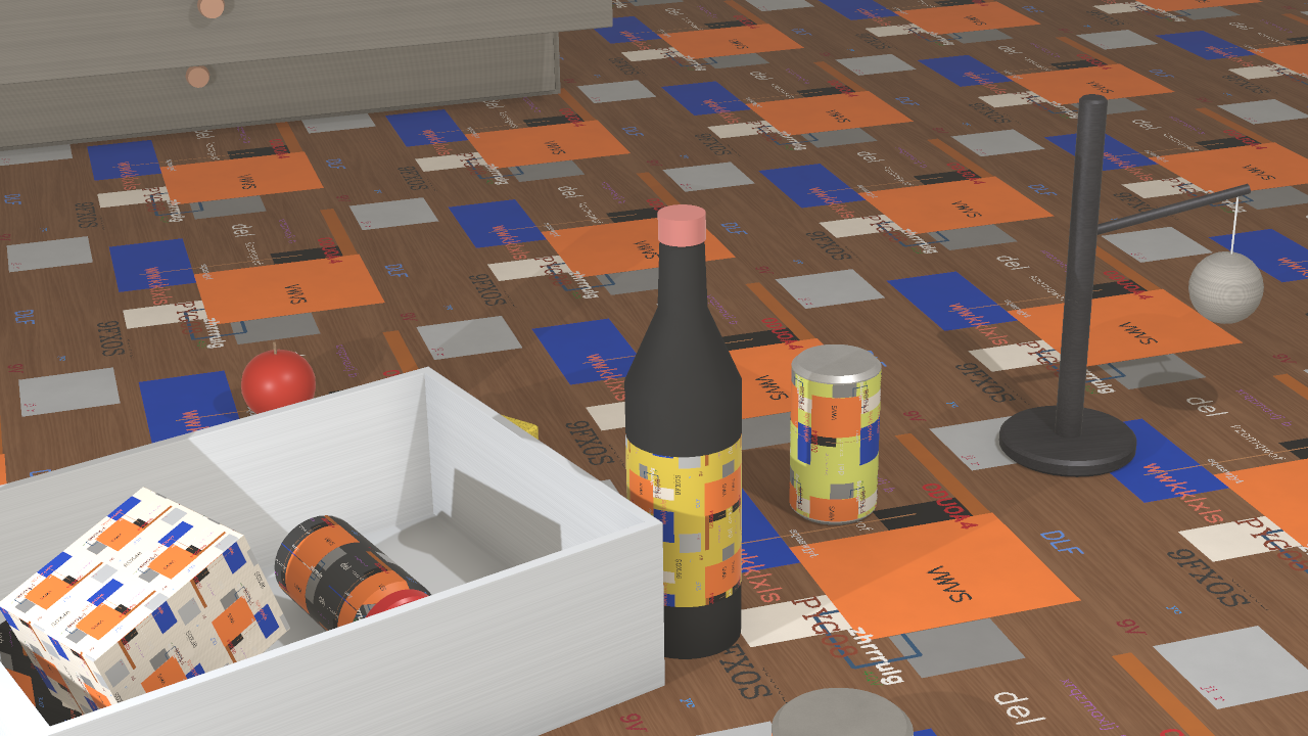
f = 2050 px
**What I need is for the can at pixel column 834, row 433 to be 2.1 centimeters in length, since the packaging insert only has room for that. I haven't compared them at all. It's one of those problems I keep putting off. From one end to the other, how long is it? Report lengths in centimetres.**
13.4

